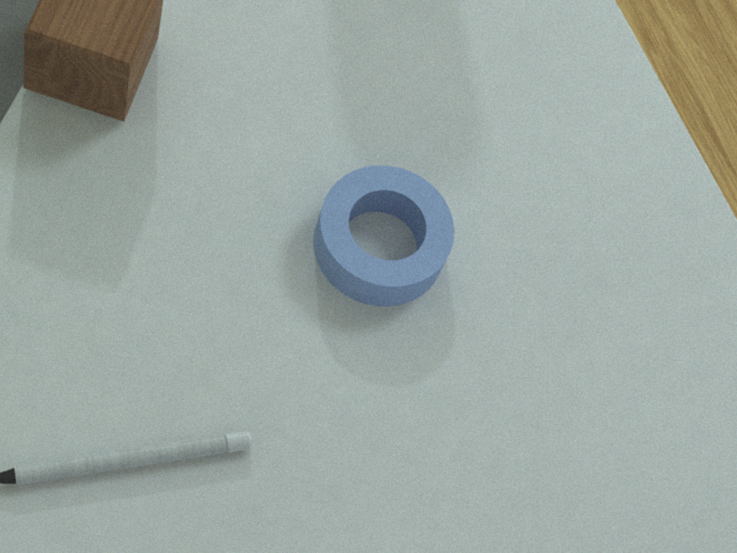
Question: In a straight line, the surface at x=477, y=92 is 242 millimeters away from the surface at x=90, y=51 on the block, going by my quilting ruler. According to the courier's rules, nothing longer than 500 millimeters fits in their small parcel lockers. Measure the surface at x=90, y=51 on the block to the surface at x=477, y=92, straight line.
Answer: 242 millimeters

